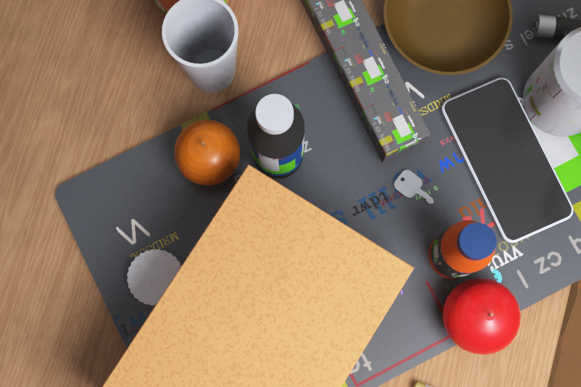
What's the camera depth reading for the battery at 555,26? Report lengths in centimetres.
83.7

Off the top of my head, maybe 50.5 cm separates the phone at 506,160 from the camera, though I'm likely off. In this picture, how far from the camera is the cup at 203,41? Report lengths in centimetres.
83.6

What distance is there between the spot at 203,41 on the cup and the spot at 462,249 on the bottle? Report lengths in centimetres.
32.4

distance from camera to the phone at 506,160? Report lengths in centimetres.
82.7

